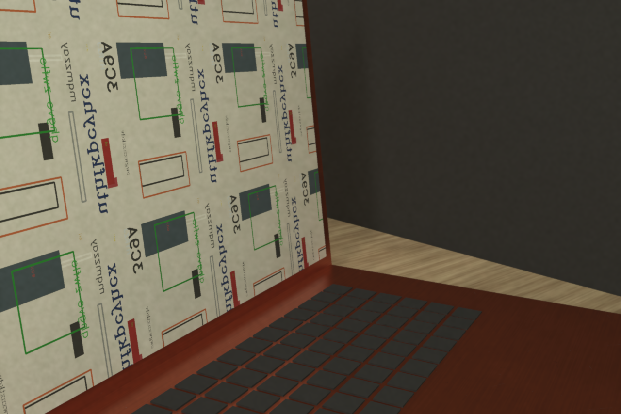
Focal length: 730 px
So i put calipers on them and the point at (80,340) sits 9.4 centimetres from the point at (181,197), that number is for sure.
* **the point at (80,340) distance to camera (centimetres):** 31.7
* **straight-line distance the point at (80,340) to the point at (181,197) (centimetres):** 9.4
